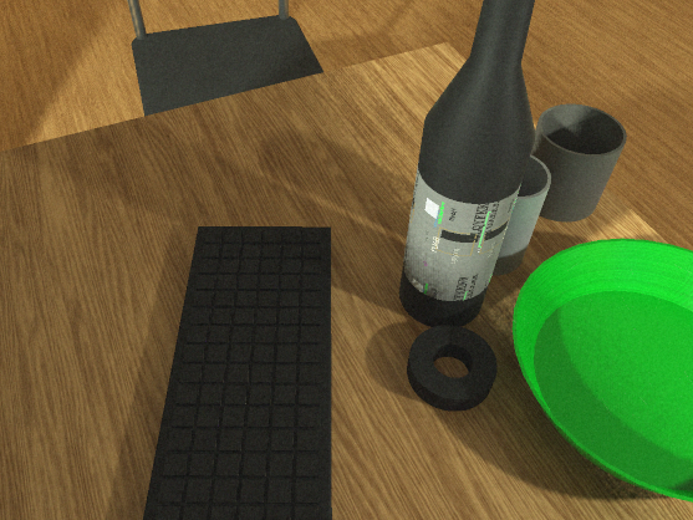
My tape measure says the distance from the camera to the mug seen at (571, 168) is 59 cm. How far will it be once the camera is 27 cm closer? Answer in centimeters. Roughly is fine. 32
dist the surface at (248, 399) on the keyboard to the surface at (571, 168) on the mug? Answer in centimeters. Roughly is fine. 36
